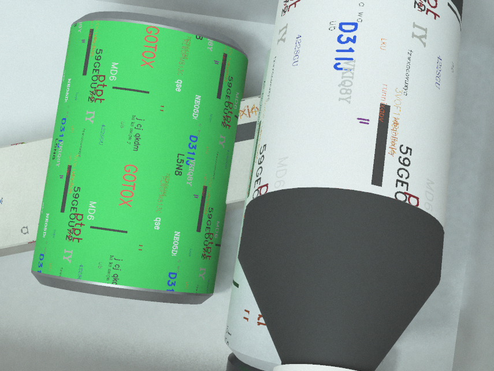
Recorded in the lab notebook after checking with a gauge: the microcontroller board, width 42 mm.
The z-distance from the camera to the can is 355 mm.
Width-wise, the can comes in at 71 mm.
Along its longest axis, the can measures 109 mm.
